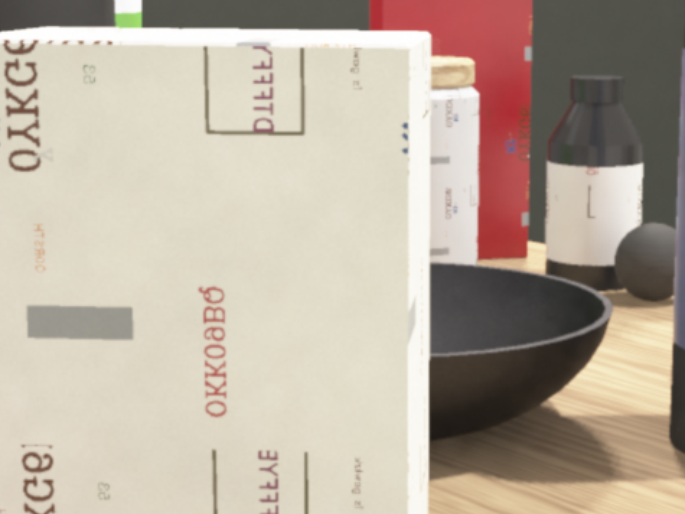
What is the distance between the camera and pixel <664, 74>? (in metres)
3.266
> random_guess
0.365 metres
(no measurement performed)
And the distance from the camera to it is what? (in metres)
3.266
